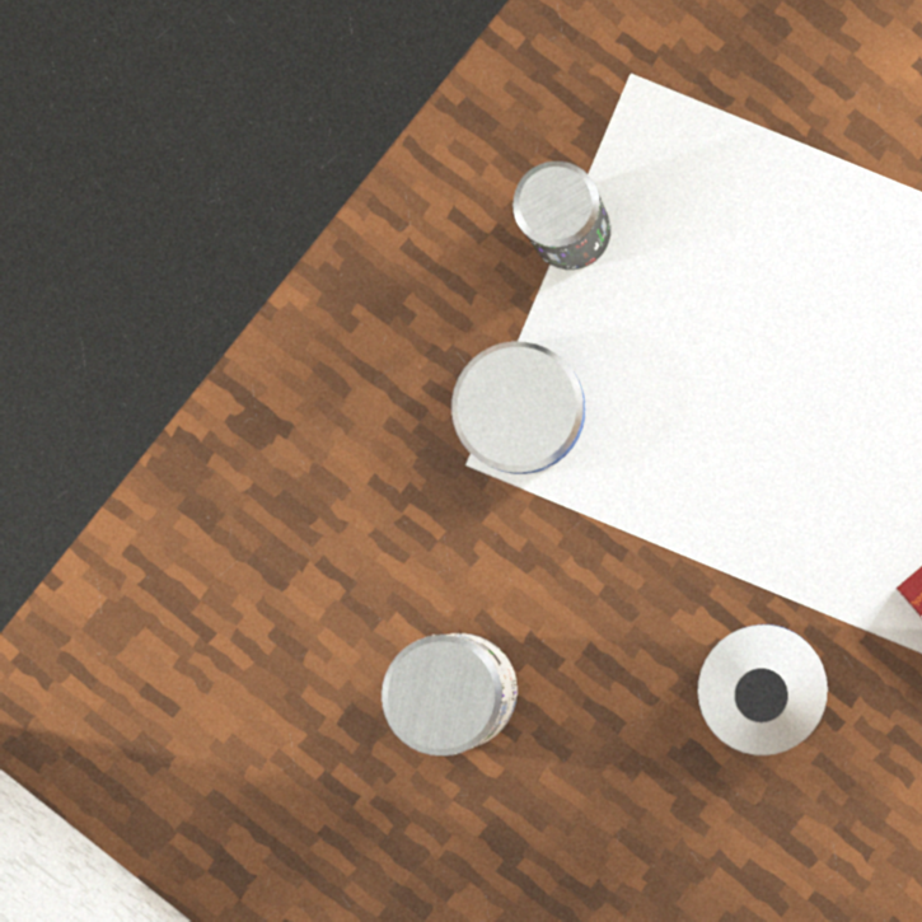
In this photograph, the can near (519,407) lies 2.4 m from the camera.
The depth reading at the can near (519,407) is 2.4 m.
